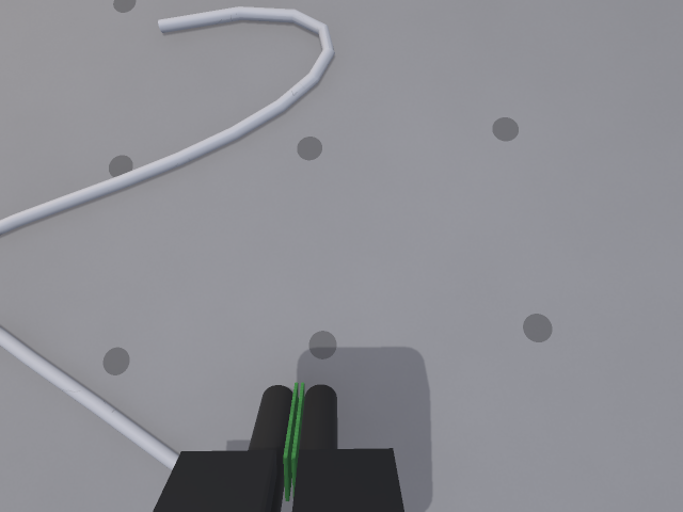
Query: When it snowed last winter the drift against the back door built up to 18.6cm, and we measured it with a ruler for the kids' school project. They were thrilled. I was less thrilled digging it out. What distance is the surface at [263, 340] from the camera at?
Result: Close to 13.3cm.
